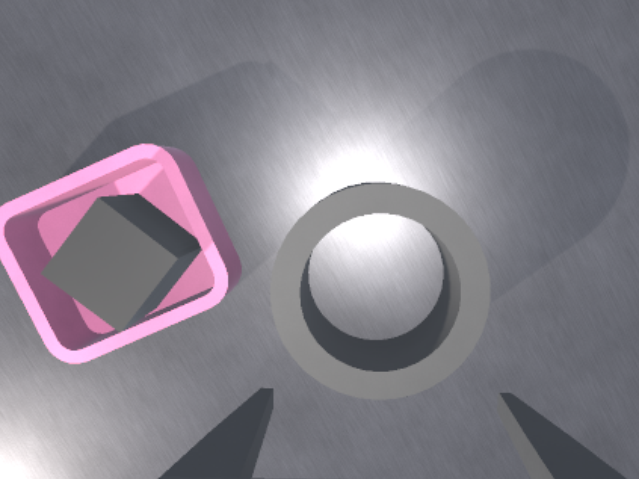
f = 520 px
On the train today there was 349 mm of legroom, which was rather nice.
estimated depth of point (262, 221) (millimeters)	291
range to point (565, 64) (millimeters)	269
